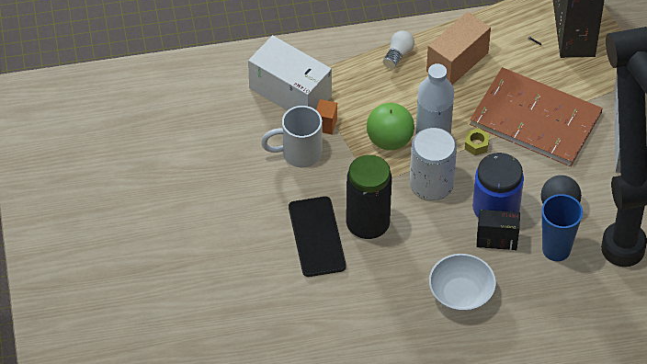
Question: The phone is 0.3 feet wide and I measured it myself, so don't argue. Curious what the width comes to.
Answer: 0.3 feet

